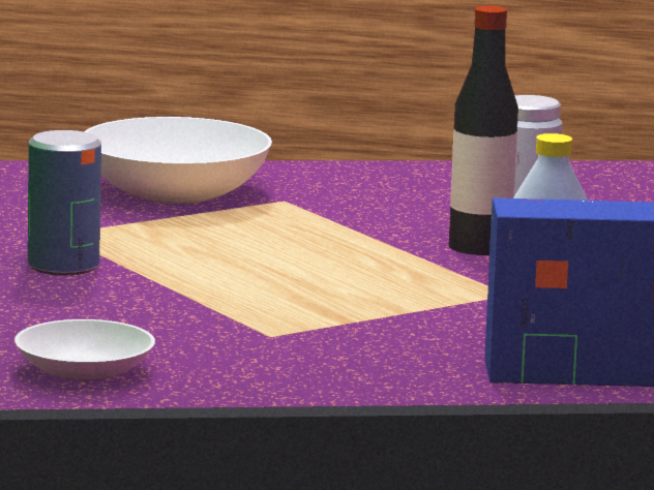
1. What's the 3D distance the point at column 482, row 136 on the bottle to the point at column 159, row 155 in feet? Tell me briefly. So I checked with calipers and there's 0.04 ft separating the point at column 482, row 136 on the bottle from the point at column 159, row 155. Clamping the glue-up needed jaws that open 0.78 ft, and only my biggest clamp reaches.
That 0.04 ft doesn't fit this picture. I'd estimate 1.4 ft.
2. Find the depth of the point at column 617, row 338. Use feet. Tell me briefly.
Somewhere near 8.4 ft.
